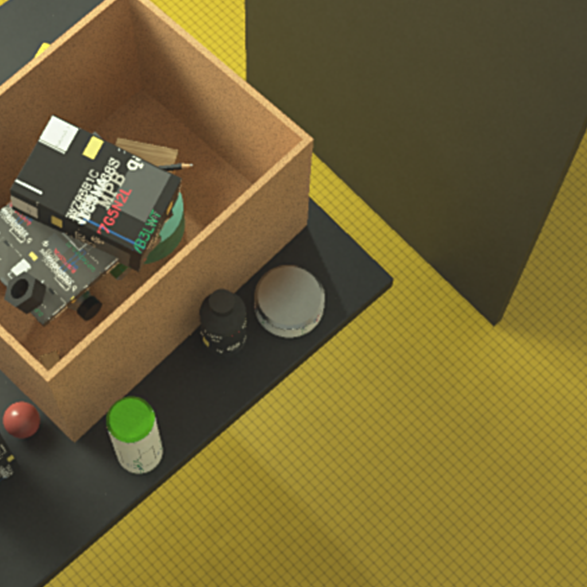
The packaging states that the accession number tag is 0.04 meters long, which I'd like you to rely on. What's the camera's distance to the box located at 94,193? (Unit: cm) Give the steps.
Physical size ≈ 16.6 cm
Edges: (27, 159), (162, 226)
Size in the image = √((162 − 27)² + (226 − 159)²) = 151 px
Focal length ≈ 1360 px
Depth = focal length × physical size ÷ size in the image = 1360 × 16.6 ÷ 151 = 149.5 cm
